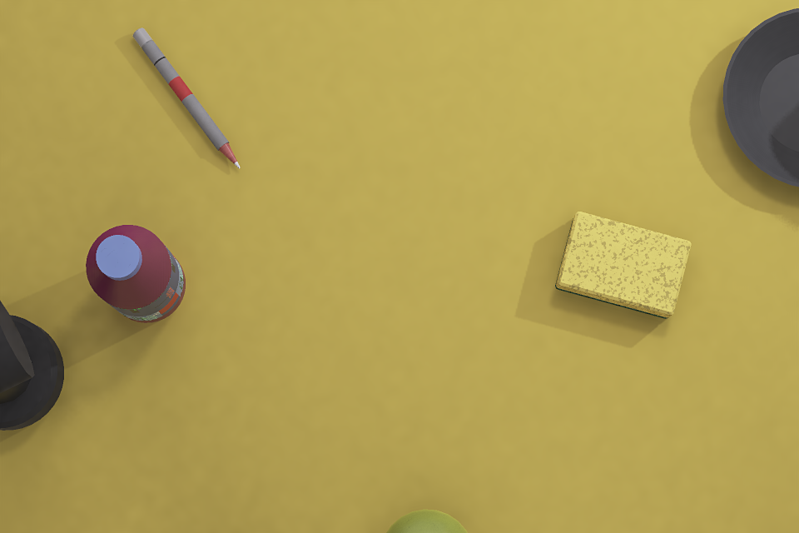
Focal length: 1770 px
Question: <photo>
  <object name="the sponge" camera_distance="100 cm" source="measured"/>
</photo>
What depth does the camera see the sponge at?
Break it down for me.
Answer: Distance from the camera: about 100.0 cm (your figure)
There's nothing to calculate: the depth is 100.0 cm.
